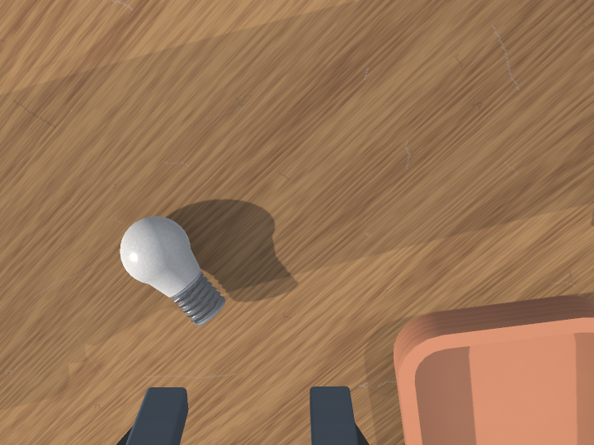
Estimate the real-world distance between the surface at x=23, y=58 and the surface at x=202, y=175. 67 mm
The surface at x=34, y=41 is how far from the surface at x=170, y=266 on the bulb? 83 mm
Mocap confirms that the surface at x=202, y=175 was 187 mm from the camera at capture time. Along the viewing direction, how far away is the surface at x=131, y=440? 107 mm
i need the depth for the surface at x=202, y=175 187 mm
